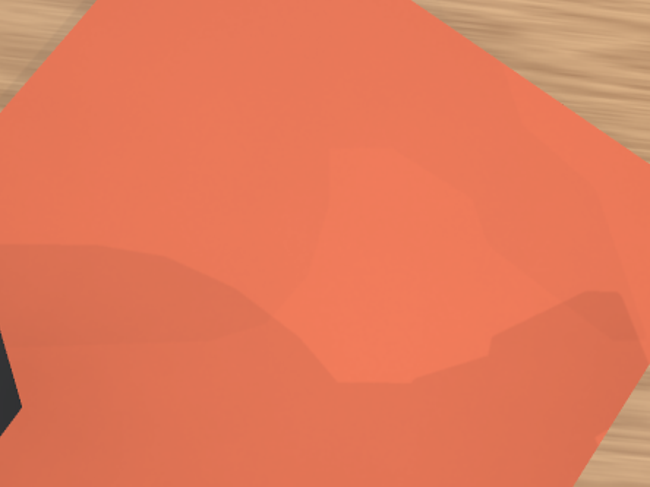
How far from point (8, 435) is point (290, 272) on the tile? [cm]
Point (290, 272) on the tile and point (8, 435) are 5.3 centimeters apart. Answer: 5.3
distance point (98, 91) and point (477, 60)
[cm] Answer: 6.9
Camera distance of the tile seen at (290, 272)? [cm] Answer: 10.2
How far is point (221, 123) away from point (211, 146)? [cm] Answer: 0.5
